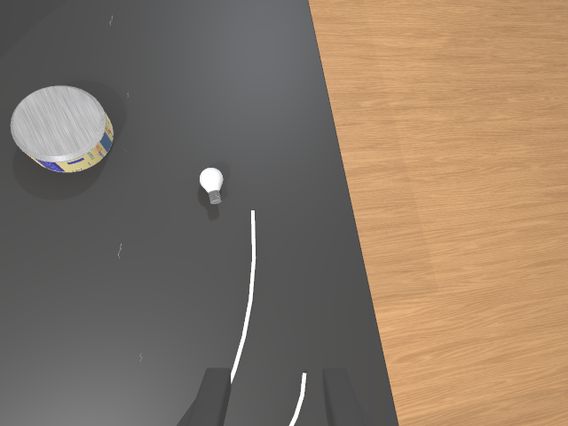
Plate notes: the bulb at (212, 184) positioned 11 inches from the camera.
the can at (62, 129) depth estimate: 10 inches
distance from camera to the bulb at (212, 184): 11 inches
